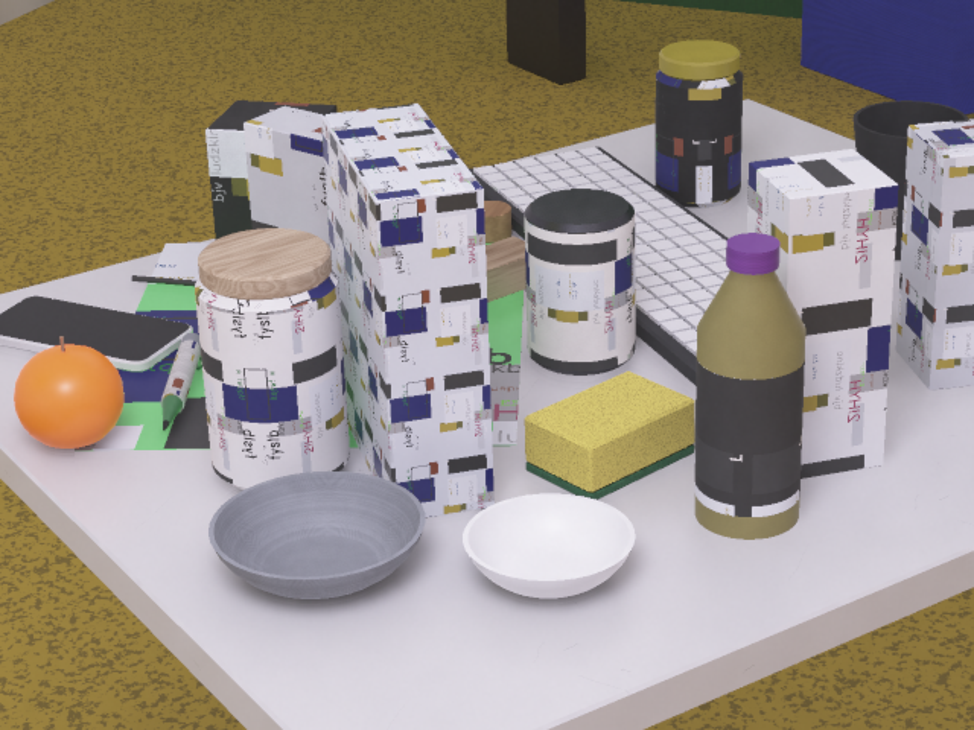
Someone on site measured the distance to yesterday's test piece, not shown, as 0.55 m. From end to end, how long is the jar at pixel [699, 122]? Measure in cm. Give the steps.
Depth ≈ 171.4 cm
Edge pixels: (699, 40), (699, 207)
Apparent size = 207 - 40 = 167 px
Focal length ≈ 2150 px
Actual size = depth · apparent size / focal length = 171.4 · 167 / 2150 = 13.3 cm
